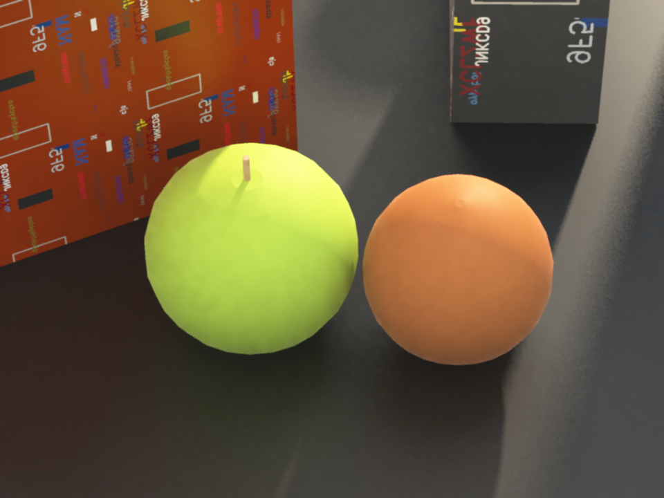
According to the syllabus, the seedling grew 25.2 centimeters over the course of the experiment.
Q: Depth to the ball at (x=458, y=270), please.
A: 74.5 centimeters
